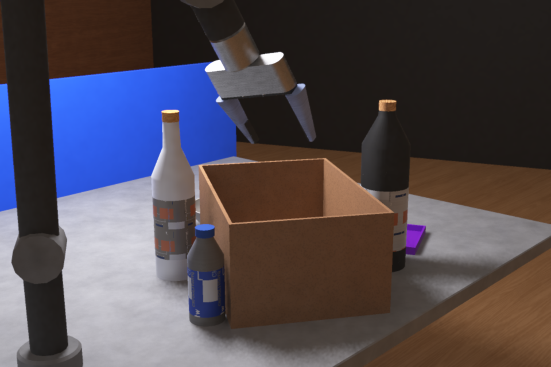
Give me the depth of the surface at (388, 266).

1.176 m

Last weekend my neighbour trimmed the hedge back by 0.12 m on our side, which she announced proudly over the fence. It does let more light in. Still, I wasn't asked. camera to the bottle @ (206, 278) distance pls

1.132 m

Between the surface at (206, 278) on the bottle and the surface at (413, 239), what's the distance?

0.56 m

